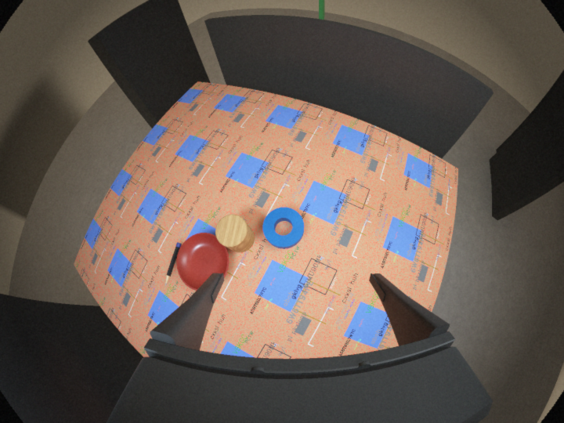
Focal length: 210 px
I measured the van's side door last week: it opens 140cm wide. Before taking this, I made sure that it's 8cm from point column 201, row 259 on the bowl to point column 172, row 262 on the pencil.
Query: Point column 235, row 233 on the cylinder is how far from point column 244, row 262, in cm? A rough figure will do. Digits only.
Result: 9
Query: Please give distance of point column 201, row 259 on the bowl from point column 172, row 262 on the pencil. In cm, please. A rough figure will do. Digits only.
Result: 8
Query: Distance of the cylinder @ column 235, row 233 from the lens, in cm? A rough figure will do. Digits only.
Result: 40
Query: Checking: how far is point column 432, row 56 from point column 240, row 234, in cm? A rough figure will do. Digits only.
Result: 71
